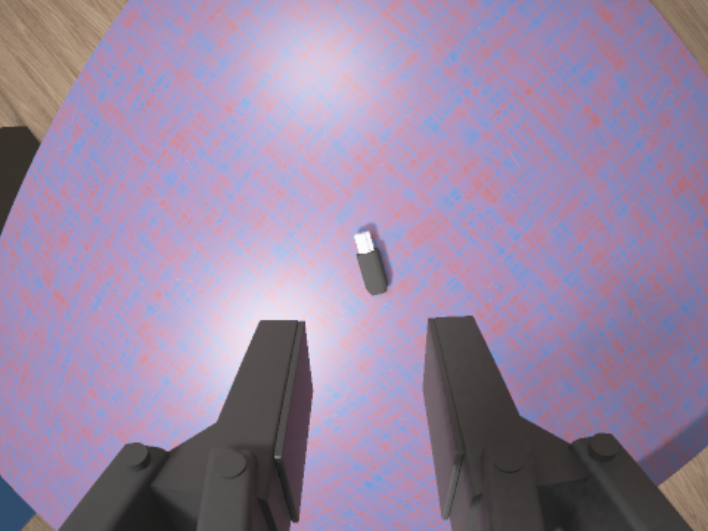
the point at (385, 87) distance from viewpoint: 32 centimetres.
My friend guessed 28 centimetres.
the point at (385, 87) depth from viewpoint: 32 centimetres.
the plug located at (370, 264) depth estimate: 34 centimetres.
